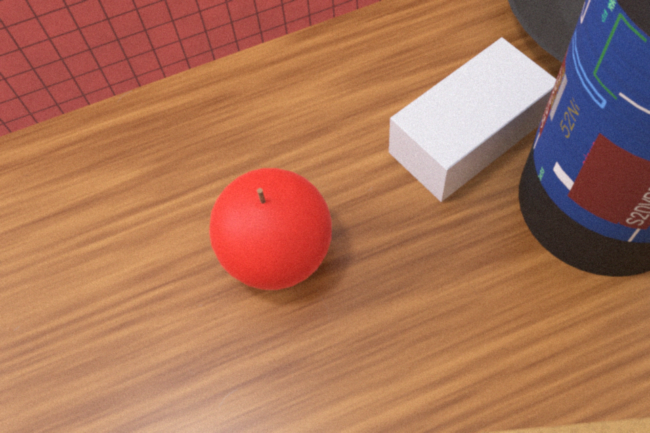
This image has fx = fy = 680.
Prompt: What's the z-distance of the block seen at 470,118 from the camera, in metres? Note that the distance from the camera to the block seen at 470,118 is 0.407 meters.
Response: 0.407

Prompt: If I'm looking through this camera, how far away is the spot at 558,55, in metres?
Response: 0.439

